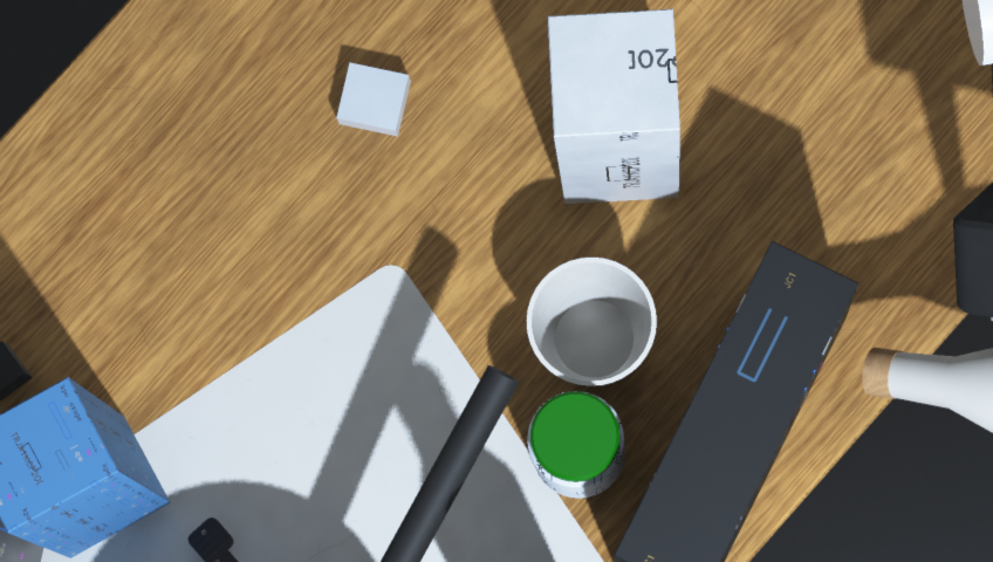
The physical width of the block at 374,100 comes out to 4 cm.
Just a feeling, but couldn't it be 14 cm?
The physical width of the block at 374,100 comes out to 4 cm.
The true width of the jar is 6 cm.
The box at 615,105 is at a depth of 193 cm.
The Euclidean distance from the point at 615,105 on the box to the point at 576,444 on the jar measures 22 cm.
